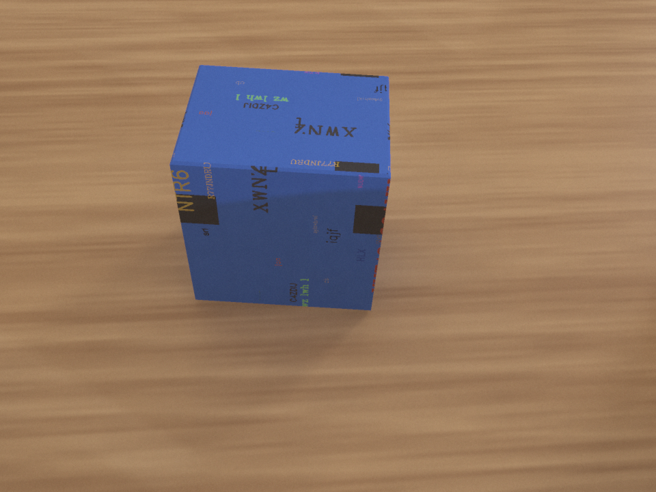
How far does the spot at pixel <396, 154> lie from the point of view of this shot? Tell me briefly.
I'd say 0.3 meters.
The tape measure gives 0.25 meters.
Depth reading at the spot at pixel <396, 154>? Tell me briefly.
Using the given value, 0.25 meters.
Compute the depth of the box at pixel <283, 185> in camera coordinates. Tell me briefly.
Depth: 0.16 meters.
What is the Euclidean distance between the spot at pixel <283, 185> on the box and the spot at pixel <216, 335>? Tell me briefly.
Straight line: 0.06 meters.
